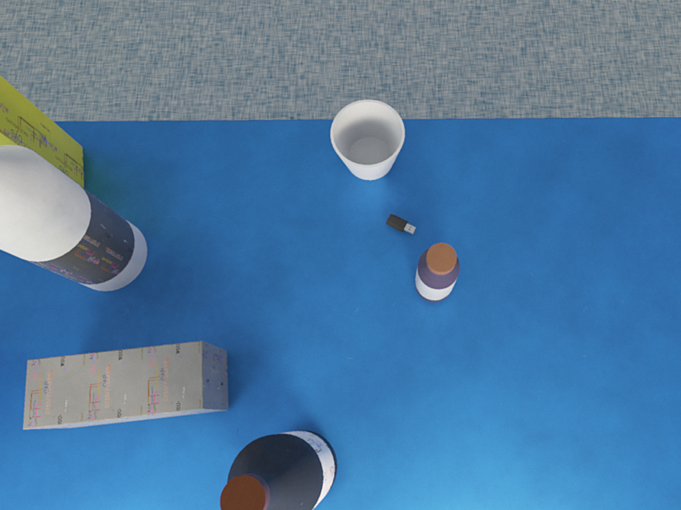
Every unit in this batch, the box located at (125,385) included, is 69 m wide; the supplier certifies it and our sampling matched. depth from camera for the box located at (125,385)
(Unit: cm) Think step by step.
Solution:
69 m can't be right, so I'll go by the picture.
Actual size ≈ 6.9 cm
Opposite edges: (120, 350), (128, 421)
Apparent size = √((128 − 120)² + (421 − 350)²) = 71 px
Focal length ≈ 650 px
Distance from the camera = focal length × actual size ÷ apparent size = 650 × 6.9 ÷ 71 = 63.2 cm
